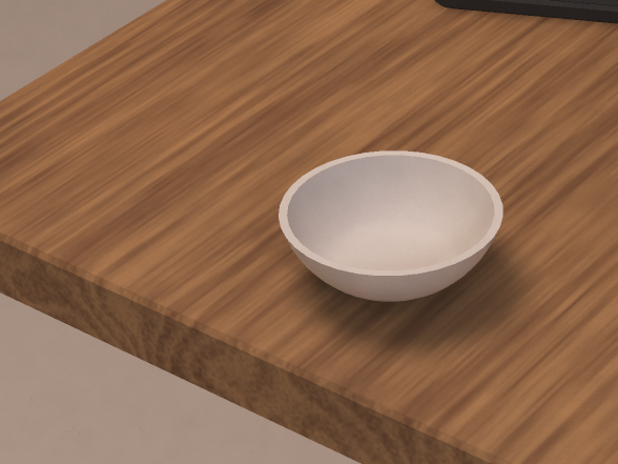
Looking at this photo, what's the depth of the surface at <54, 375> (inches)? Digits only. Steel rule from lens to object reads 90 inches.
90
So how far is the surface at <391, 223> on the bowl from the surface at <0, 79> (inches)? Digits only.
79
